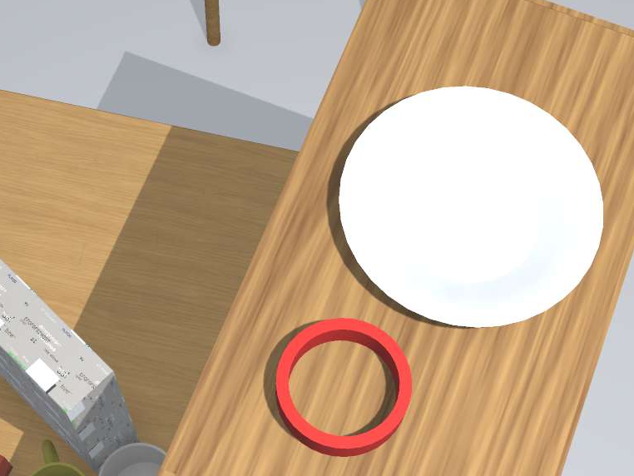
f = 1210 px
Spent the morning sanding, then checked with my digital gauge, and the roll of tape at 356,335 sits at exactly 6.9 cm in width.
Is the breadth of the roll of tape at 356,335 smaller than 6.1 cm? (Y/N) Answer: N
